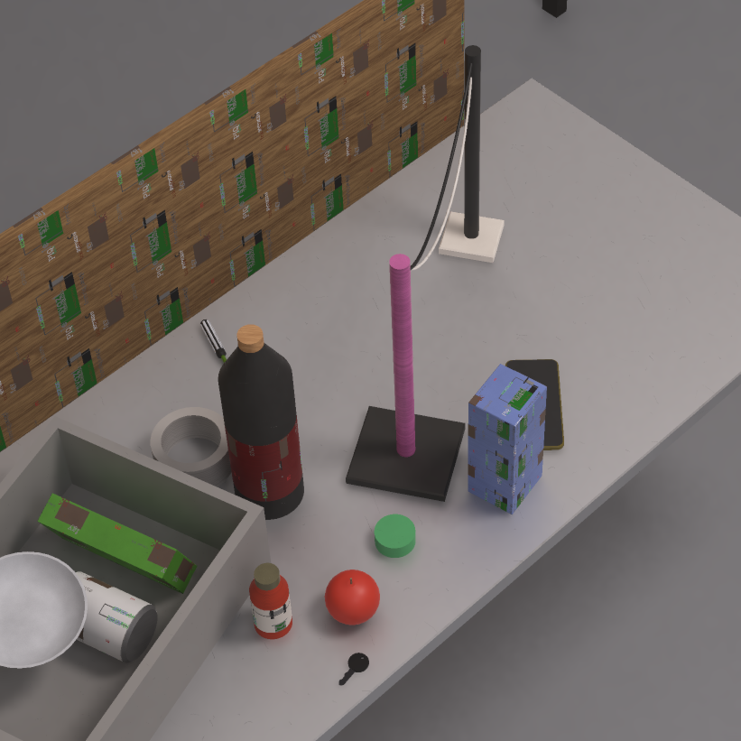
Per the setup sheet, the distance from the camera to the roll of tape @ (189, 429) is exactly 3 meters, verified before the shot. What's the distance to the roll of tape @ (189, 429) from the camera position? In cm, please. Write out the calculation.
Distance from the camera: about 300.0 cm, as given
No estimate is needed, so the answer is 300.0 cm.
